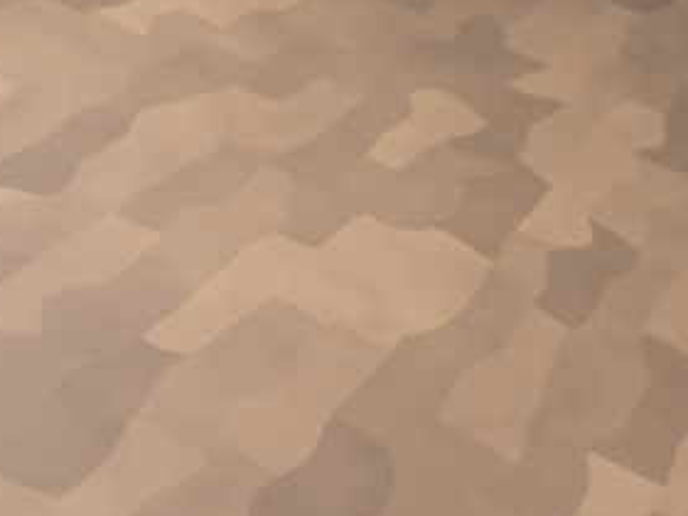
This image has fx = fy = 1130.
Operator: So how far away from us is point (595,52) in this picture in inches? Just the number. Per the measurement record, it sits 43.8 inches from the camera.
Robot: 43.8
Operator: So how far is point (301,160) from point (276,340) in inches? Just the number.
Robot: 7.9
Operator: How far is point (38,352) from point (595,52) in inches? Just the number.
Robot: 27.5
